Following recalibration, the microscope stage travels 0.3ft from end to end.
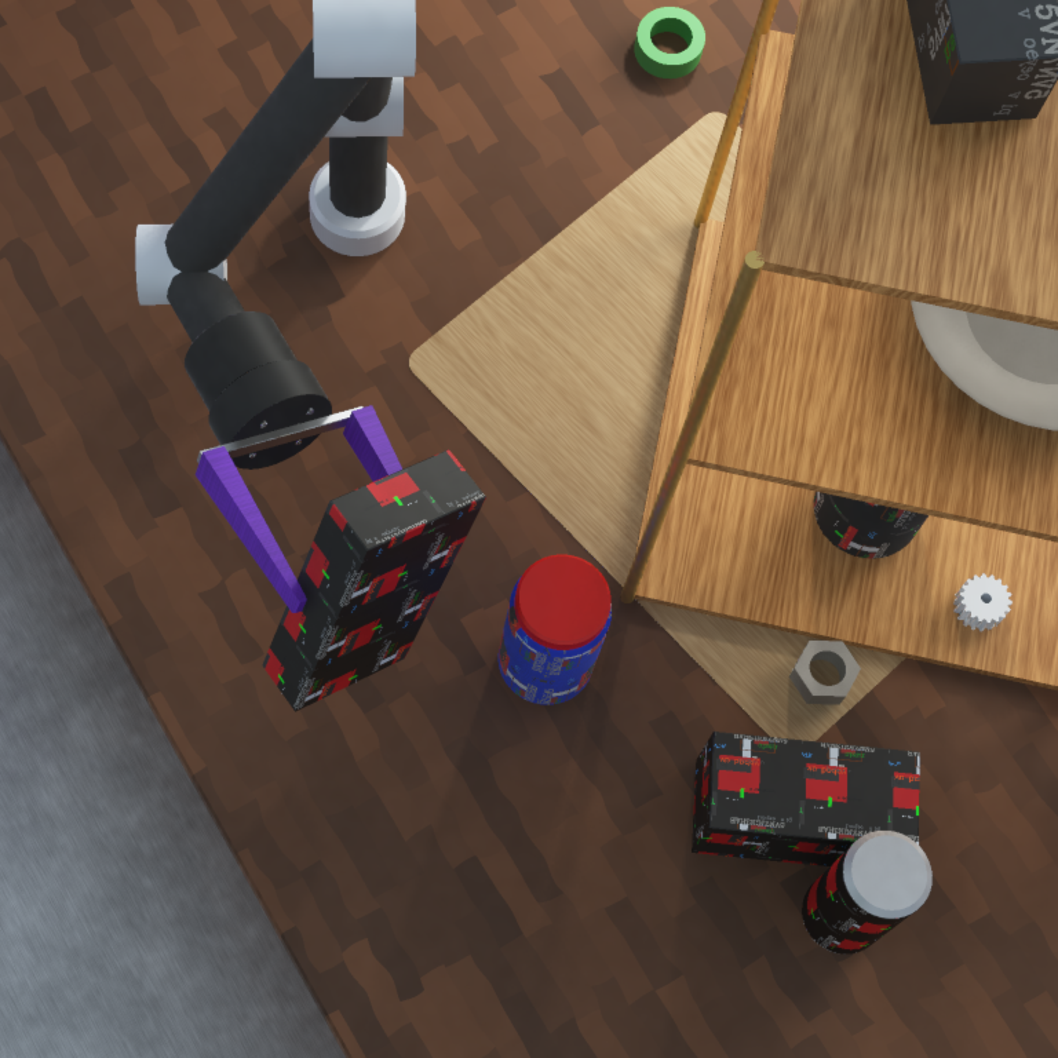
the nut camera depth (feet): 4.8
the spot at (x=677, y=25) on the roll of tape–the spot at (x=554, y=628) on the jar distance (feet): 1.8
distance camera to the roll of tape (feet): 5.4
